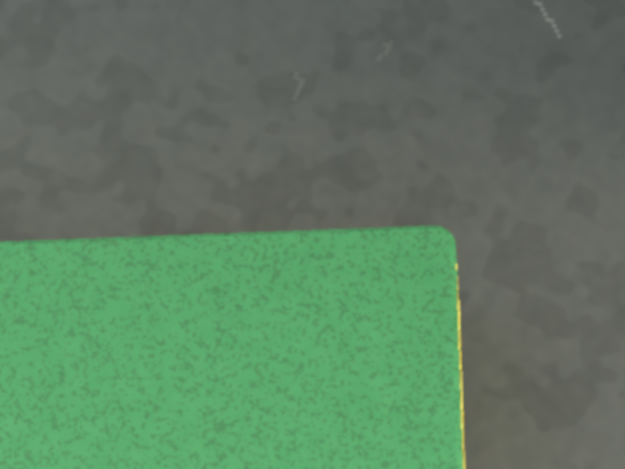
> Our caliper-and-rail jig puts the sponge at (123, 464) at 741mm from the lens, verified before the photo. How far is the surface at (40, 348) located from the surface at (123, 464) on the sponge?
25mm
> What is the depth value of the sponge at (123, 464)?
741mm
